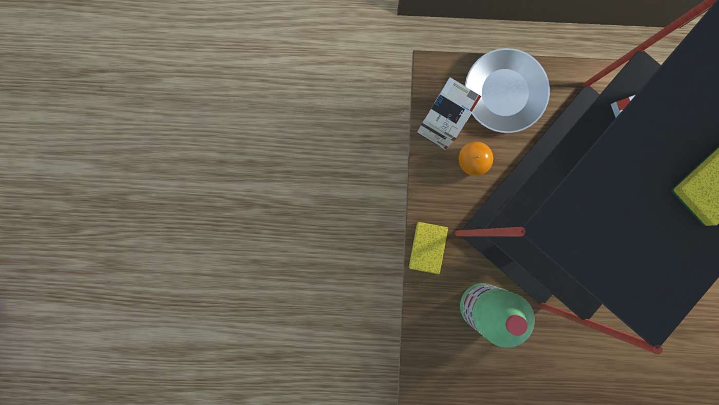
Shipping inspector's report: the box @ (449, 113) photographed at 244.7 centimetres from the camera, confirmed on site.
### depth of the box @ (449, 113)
244.7 centimetres

